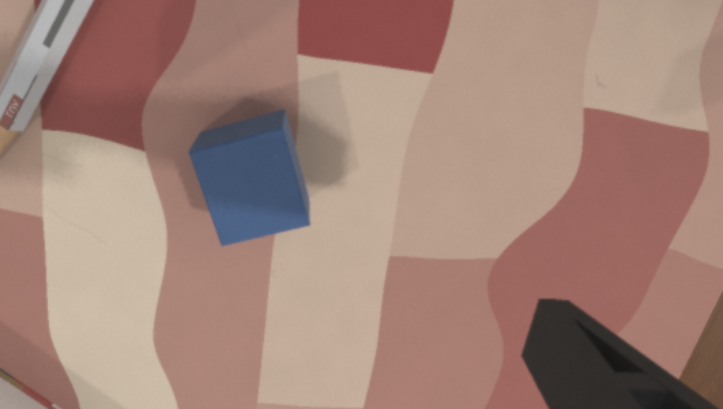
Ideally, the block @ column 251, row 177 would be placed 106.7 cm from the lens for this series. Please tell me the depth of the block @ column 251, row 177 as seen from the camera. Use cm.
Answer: 12.5 centimetres
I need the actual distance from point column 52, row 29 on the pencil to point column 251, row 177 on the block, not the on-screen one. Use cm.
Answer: 5.2 centimetres
